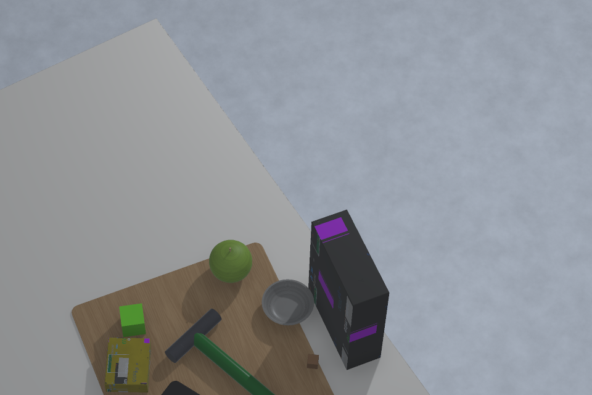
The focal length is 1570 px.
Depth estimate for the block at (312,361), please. Seen from the camera, the block at (312,361) lies at a depth of 2.62 meters.
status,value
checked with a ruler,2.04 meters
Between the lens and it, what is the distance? Seen from the camera, the block at (312,361) lies at a depth of 2.04 meters.
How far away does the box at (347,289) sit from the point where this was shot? The z-distance from the camera to the box at (347,289) is 1.92 meters.
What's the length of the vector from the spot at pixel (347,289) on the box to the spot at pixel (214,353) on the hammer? The segment joining the spot at pixel (347,289) on the box and the spot at pixel (214,353) on the hammer has a length of 0.23 meters.
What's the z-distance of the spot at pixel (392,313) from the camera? The spot at pixel (392,313) is at a depth of 2.88 meters.
